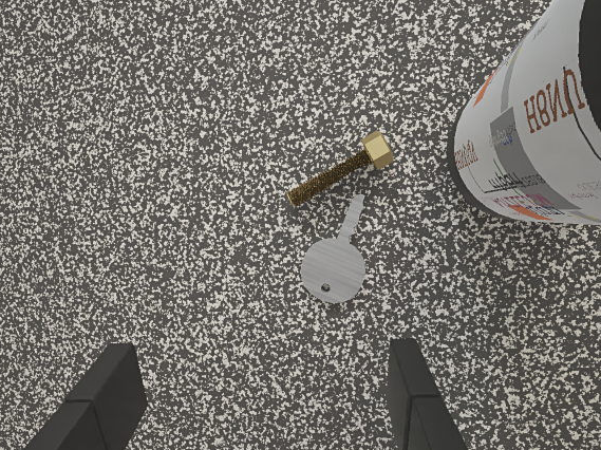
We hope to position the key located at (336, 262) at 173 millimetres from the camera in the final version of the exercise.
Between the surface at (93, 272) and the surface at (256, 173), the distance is 99 millimetres.
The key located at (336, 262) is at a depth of 152 millimetres.
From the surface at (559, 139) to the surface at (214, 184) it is 135 millimetres.
